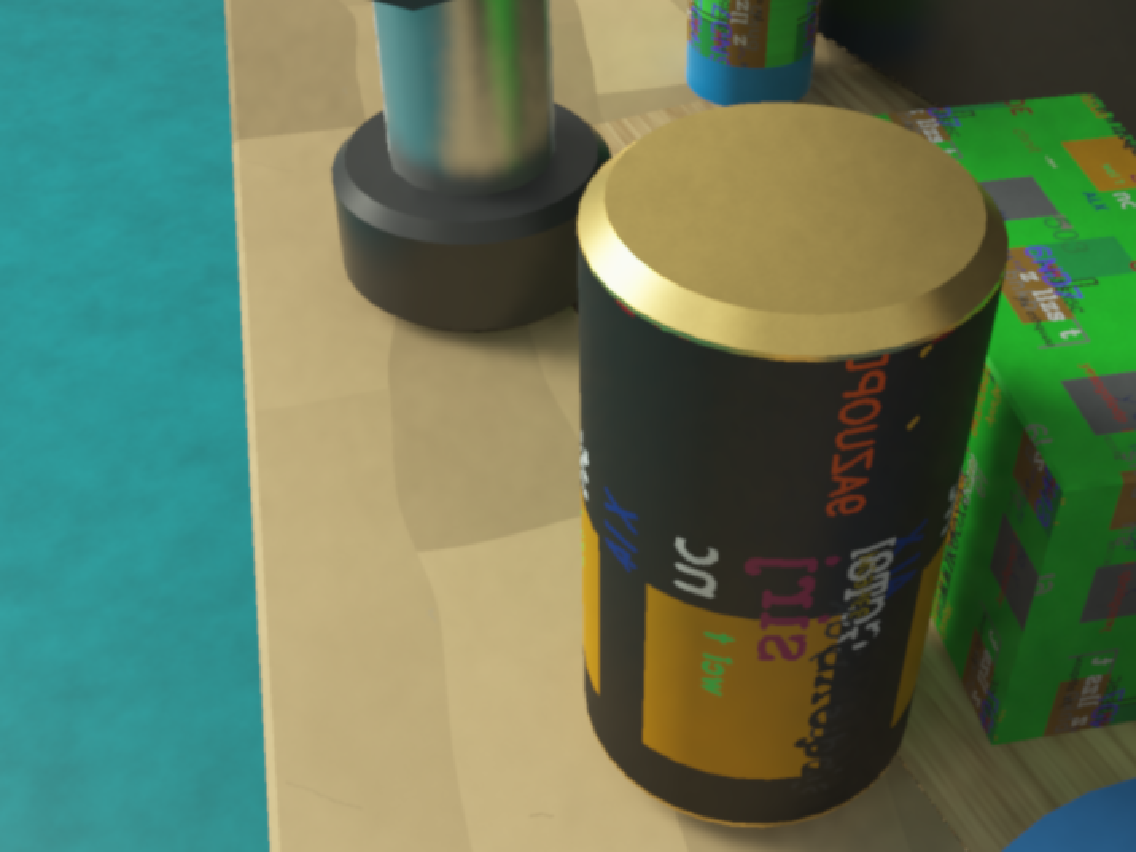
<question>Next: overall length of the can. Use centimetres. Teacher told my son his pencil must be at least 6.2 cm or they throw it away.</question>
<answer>13.1 cm.</answer>
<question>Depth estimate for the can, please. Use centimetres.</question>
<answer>22 cm.</answer>
